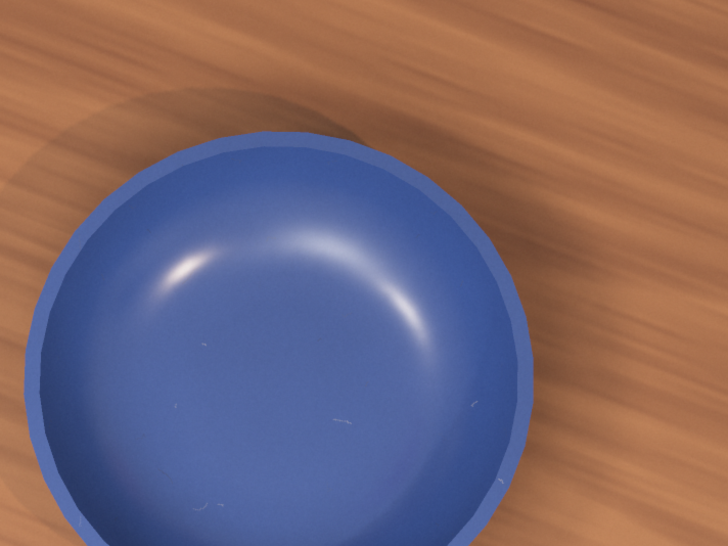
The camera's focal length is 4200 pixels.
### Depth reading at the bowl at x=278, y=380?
81.9 centimeters.

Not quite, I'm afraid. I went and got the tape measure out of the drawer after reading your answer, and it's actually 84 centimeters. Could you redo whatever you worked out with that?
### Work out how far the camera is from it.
84 centimeters.

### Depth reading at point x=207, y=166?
83.2 centimeters.

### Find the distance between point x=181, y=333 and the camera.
84.2 centimeters.

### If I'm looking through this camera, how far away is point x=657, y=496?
83.9 centimeters.

